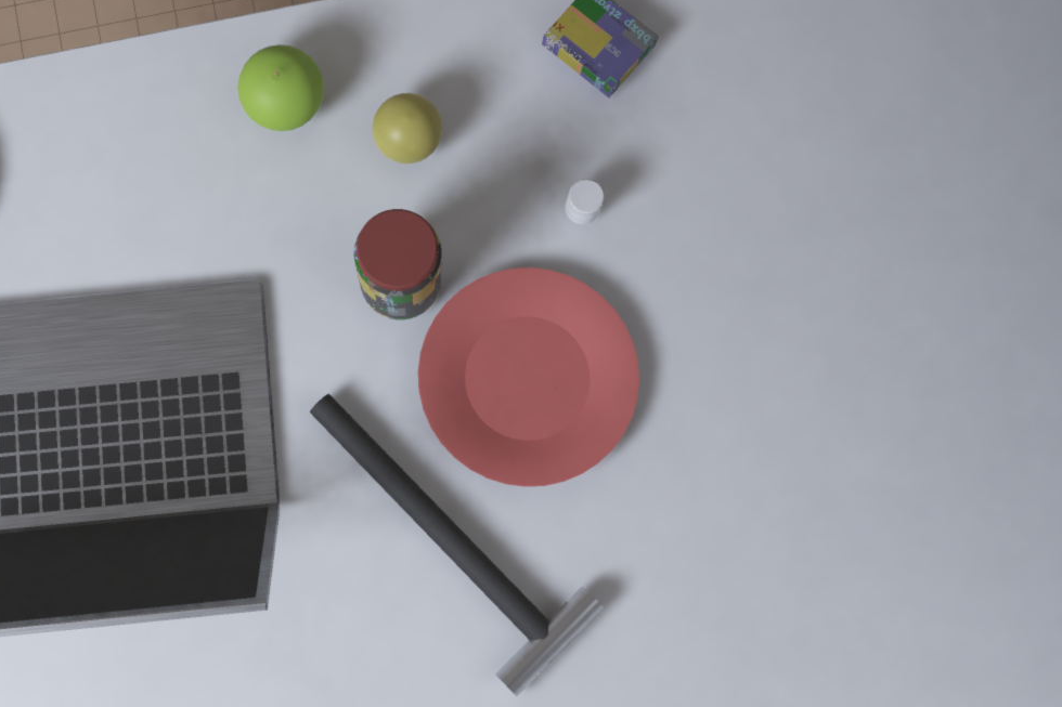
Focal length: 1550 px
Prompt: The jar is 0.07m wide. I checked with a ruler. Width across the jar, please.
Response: 0.07m

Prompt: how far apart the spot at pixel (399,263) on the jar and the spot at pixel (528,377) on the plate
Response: Roughly 0.19m

